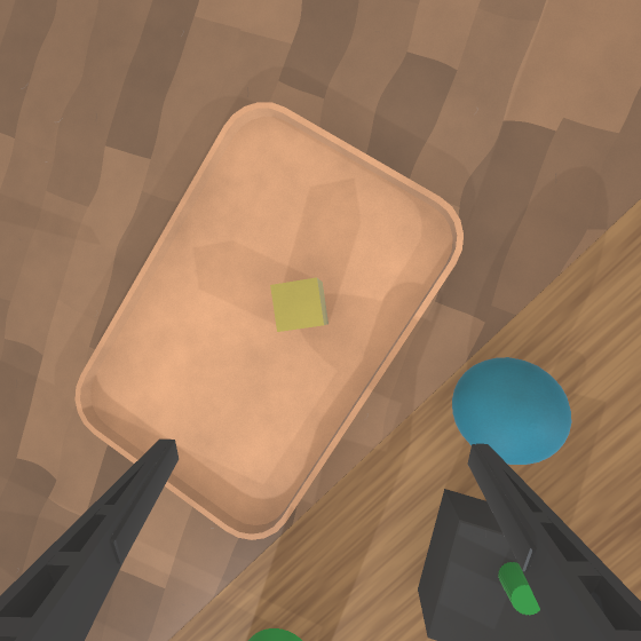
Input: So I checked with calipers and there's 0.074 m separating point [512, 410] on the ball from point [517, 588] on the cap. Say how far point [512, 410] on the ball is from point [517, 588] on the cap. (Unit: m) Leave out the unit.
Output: 0.074
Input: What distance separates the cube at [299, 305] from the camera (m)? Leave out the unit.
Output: 0.161
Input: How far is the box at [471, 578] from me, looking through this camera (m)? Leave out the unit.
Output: 0.15
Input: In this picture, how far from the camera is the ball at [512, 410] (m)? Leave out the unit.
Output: 0.131
